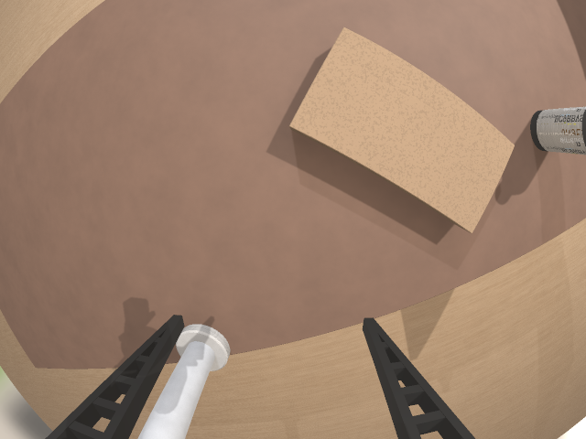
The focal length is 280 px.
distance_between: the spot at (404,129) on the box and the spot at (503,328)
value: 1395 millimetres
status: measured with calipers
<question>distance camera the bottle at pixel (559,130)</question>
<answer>Approx. 203 millimetres</answer>
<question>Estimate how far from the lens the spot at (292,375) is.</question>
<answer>Approx. 1131 millimetres</answer>
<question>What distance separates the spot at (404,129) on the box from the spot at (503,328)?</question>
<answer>1395 millimetres</answer>
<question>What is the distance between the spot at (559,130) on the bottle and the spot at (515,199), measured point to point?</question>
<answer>Approx. 110 millimetres</answer>
